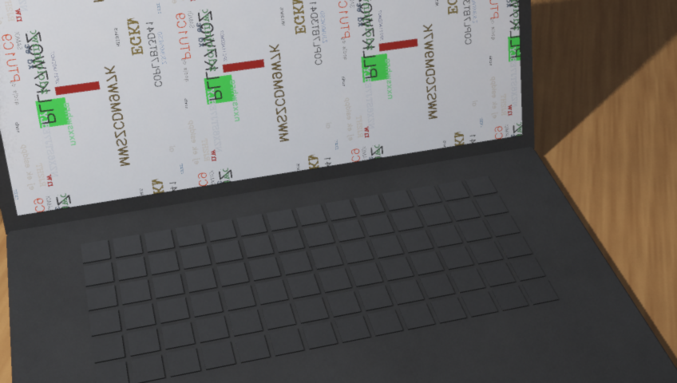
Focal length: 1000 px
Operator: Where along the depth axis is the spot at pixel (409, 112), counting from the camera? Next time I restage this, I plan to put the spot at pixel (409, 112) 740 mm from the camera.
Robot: 651 mm
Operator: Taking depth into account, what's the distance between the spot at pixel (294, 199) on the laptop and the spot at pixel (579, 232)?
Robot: 180 mm
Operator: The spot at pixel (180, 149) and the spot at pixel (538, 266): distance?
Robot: 231 mm
